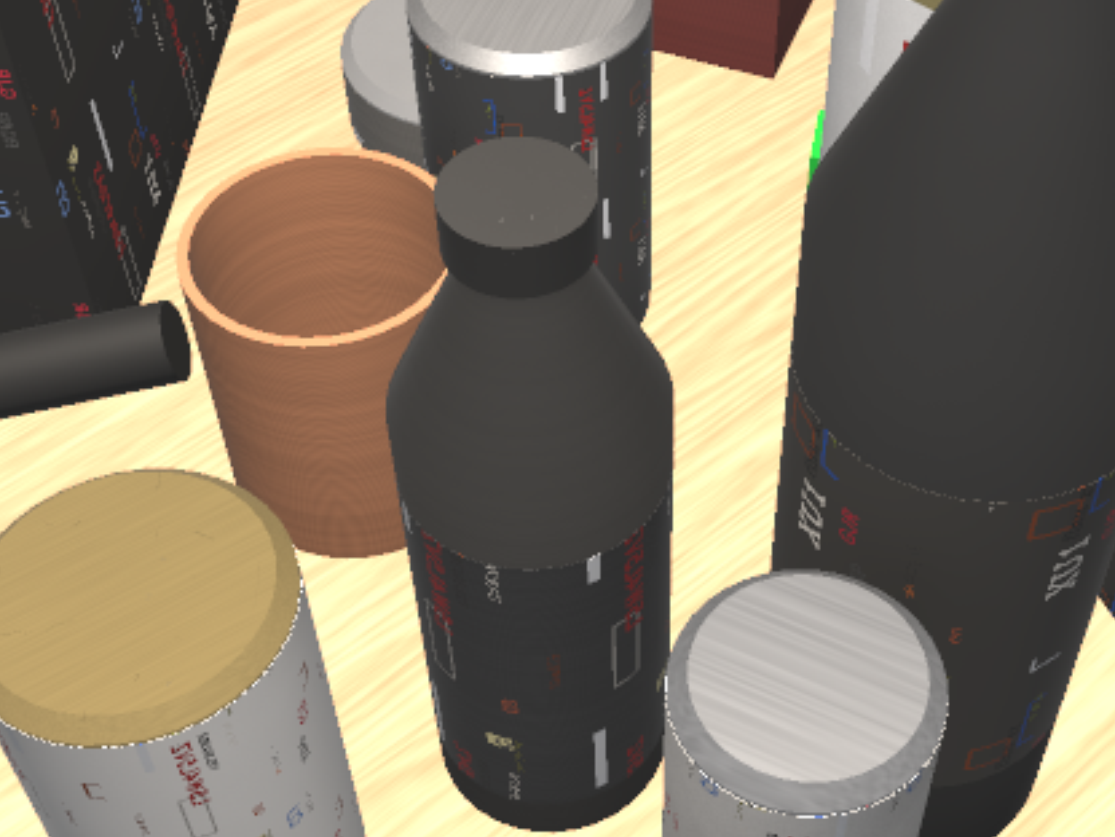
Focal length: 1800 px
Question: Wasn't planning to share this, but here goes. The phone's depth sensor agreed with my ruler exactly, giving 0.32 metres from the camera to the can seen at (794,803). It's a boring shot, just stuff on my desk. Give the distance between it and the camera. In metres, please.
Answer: 0.32

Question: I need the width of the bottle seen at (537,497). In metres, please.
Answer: 0.06

